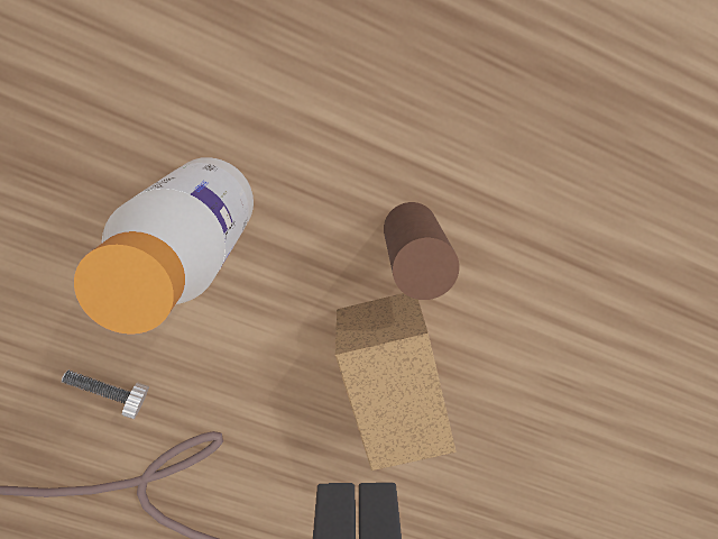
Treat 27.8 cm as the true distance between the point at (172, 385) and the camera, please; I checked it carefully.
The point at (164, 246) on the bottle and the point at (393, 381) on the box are 11.6 cm apart.
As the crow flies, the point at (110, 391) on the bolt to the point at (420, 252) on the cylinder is 17.4 cm.
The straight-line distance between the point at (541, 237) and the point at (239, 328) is 15.3 cm.
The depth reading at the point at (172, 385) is 27.8 cm.
